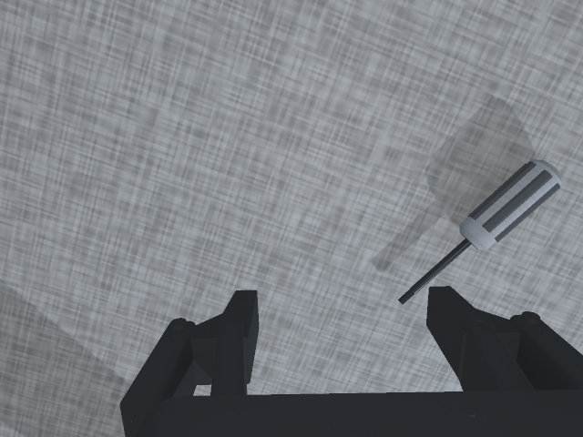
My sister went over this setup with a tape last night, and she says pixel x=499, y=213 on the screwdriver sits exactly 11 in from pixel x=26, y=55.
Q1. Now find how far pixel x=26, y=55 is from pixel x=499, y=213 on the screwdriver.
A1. 11 in

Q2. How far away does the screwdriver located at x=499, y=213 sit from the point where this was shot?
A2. 9 in

